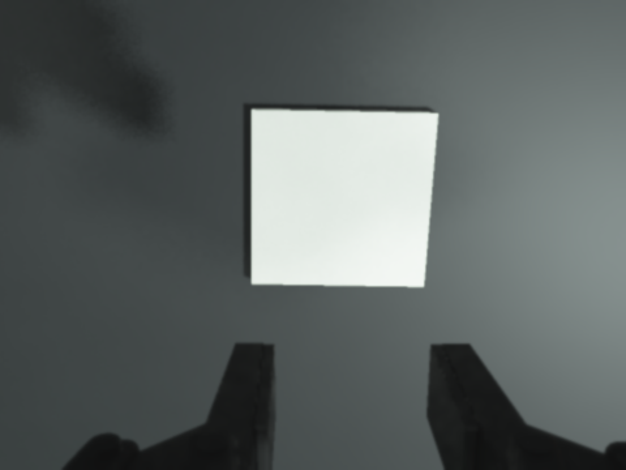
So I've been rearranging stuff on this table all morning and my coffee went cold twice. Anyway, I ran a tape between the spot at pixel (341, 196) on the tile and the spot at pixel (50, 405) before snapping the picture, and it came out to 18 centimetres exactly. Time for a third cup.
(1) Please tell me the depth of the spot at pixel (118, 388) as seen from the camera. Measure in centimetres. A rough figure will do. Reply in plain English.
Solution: 34 centimetres from the camera.
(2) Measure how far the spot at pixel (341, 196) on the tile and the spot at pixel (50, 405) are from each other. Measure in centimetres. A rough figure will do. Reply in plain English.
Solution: I get 18 centimetres.
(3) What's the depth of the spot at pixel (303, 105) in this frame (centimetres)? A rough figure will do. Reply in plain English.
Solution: That's 30 centimetres.
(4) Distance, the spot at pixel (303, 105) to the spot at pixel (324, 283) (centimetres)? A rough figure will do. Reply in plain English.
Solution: Straight line: 8 centimetres.
